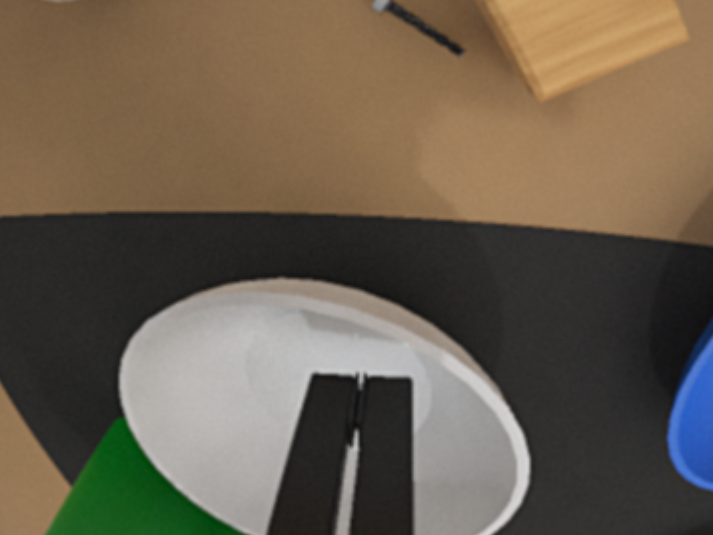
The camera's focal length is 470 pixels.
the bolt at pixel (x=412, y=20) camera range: 9 centimetres.
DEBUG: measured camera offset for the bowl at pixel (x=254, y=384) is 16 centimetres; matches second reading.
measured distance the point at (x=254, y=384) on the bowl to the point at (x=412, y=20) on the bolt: 12.6 centimetres.
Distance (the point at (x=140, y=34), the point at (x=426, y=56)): 7.8 centimetres.
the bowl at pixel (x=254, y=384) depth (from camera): 16 centimetres.
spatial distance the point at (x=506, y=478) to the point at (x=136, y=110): 15 centimetres.
